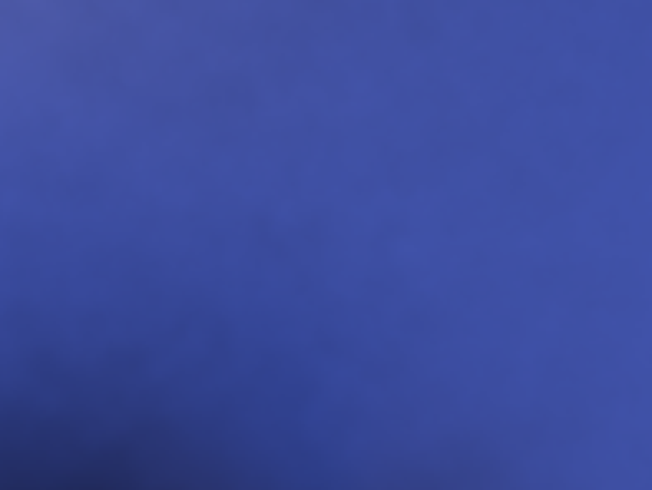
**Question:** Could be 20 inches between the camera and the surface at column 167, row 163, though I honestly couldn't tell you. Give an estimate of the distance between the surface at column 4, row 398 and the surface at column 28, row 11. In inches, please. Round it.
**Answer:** 2 inches

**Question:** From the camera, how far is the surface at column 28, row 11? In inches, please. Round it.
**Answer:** 3 inches

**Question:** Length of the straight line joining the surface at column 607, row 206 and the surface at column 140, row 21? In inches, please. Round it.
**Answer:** 2 inches

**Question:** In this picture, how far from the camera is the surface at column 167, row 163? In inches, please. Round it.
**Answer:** 3 inches

